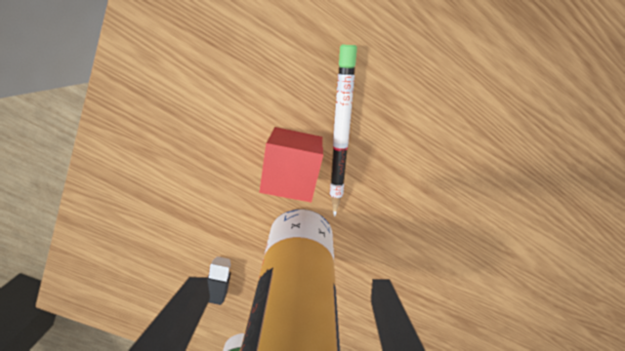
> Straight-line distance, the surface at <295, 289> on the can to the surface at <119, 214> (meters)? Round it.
0.18
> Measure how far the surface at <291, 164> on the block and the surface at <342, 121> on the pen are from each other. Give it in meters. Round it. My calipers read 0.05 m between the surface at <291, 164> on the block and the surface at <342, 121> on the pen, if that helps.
0.05
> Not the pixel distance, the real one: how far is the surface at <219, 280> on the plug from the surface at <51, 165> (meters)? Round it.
1.19
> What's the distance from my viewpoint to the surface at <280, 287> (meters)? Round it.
0.16
